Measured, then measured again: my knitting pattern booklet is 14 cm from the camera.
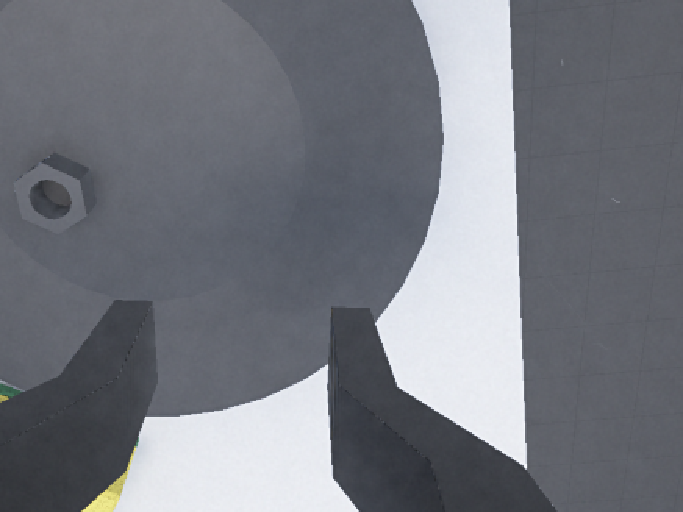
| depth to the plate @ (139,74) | 23.3 cm. |
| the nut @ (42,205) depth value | 24.7 cm. |
